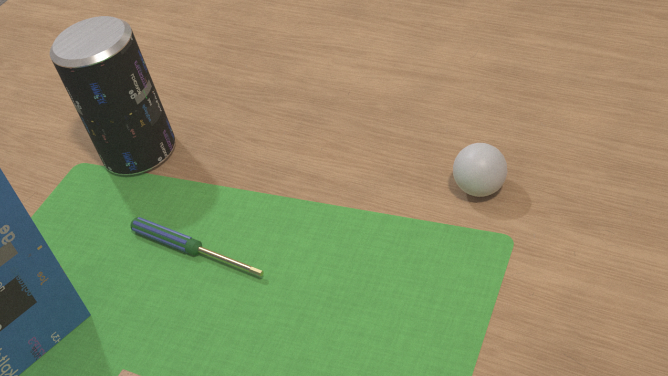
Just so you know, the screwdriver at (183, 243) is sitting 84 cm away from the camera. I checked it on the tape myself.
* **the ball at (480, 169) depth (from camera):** 80 cm
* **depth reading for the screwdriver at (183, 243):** 84 cm
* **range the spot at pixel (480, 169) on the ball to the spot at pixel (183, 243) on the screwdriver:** 30.4 cm
